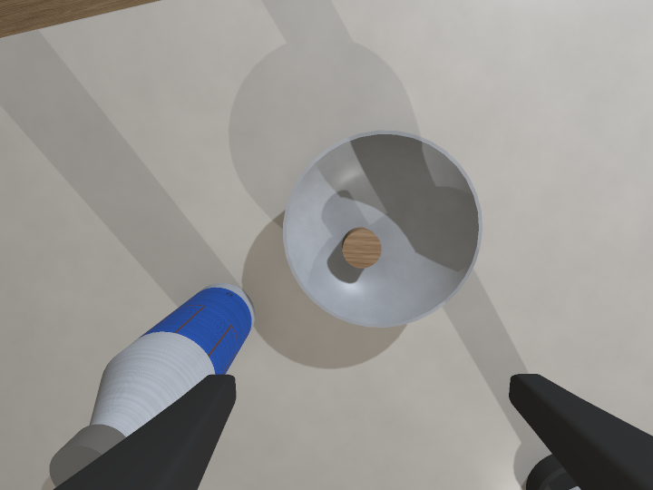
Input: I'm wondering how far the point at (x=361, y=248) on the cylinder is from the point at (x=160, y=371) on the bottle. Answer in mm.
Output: ~179 mm
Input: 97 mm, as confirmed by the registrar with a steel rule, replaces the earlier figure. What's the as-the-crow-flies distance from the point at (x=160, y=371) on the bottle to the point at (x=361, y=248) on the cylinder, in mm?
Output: 97 mm
